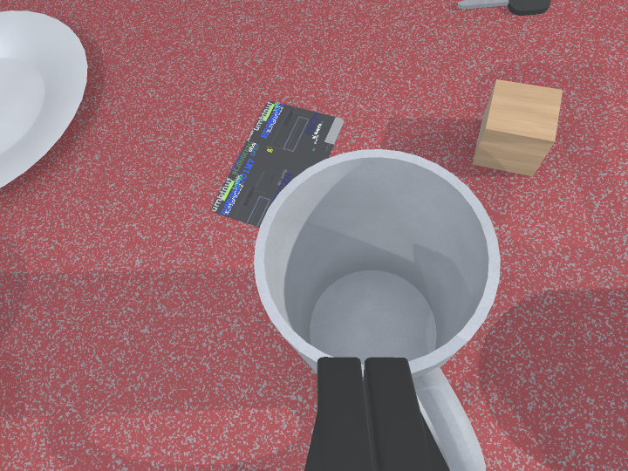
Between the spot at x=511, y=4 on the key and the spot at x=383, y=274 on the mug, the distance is 8.3in.
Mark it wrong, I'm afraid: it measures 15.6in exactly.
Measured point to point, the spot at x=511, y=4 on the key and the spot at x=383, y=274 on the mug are 15.6in apart.
